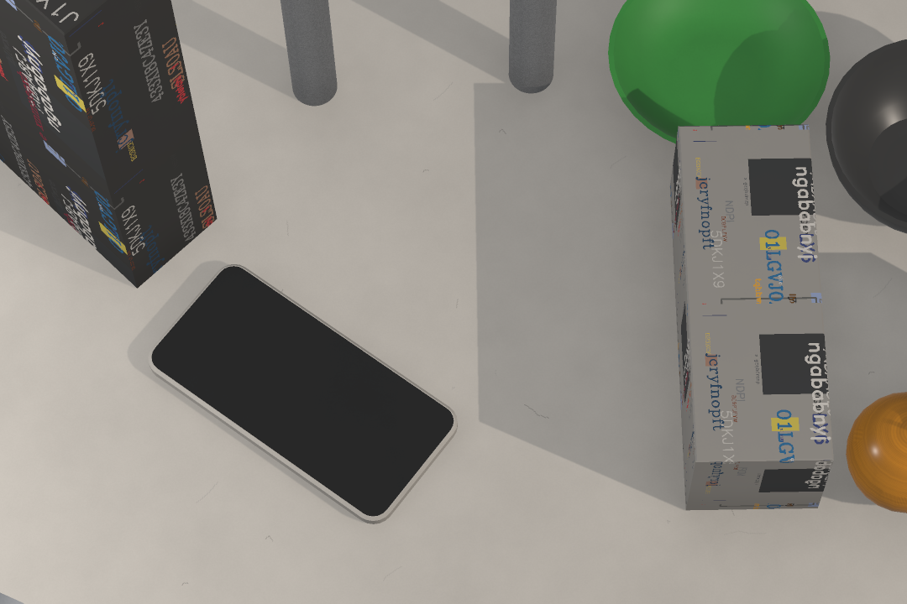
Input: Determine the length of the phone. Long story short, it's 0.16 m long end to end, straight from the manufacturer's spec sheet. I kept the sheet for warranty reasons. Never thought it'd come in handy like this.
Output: 0.16 m
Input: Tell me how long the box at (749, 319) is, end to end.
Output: 0.2 m
